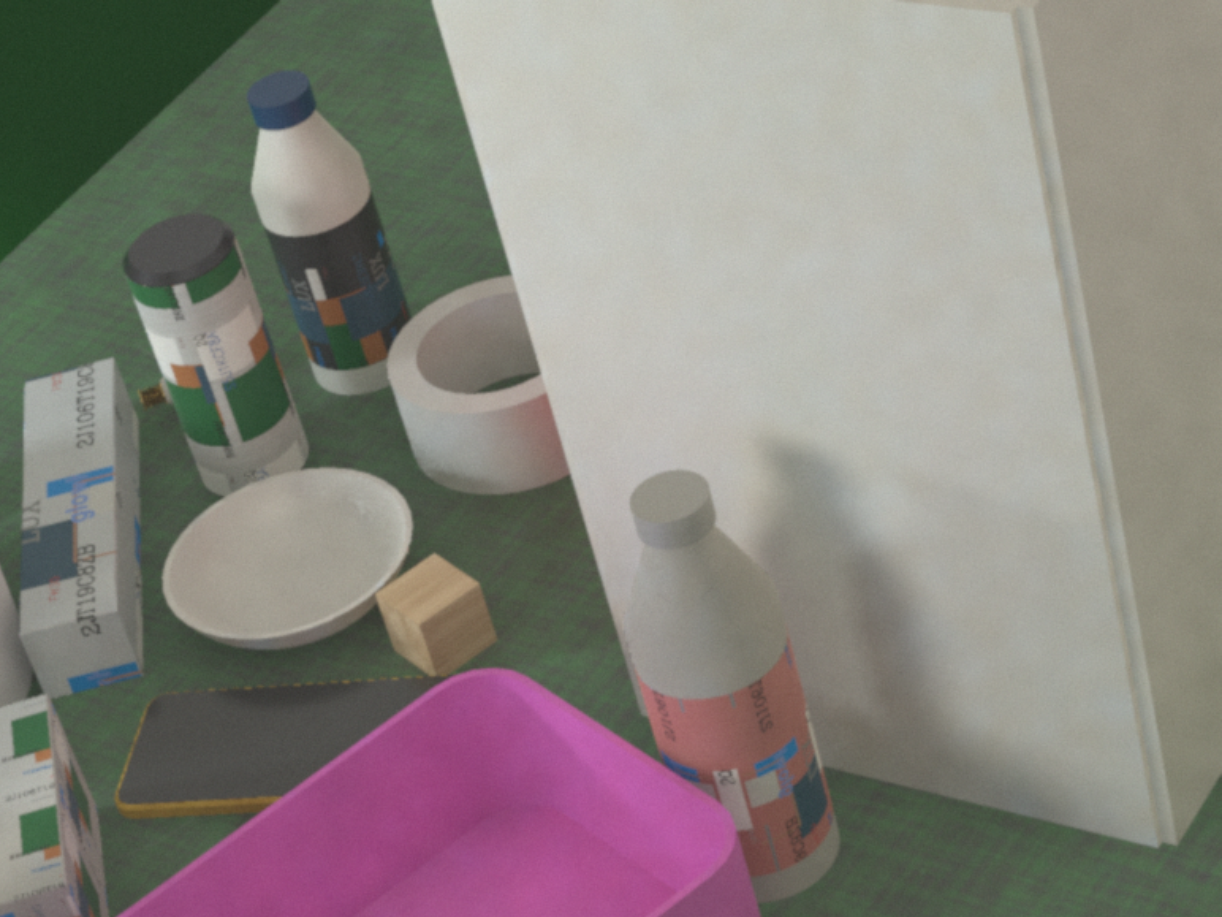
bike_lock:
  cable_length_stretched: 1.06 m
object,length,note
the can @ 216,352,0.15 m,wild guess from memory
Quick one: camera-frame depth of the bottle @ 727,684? 1.35 m
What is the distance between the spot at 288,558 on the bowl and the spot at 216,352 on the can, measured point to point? 0.1 m
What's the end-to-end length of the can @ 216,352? 0.13 m
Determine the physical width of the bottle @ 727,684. 0.06 m
